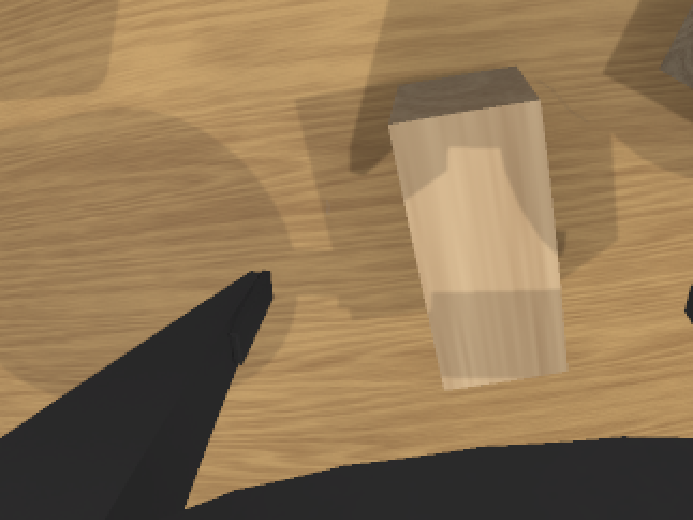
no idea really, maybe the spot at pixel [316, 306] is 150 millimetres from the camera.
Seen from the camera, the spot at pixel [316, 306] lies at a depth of 170 millimetres.
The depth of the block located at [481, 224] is 116 millimetres.
